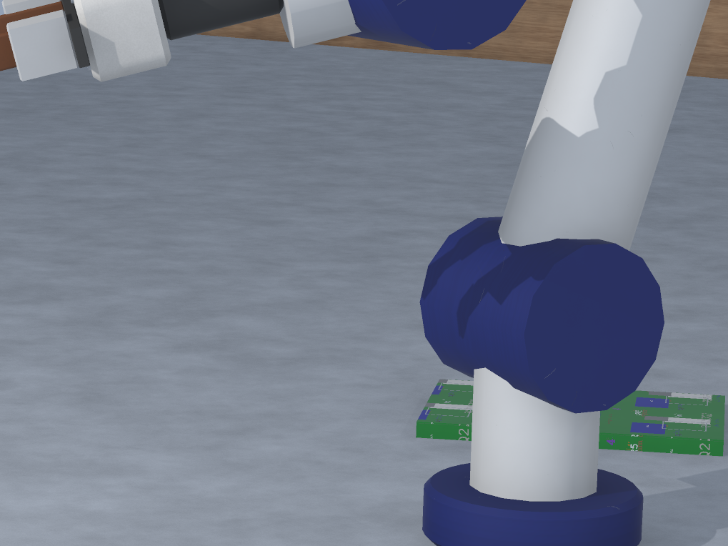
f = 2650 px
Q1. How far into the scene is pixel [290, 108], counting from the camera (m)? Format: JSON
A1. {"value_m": 4.08}

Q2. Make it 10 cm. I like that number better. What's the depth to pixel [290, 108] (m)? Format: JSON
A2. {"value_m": 4.08}

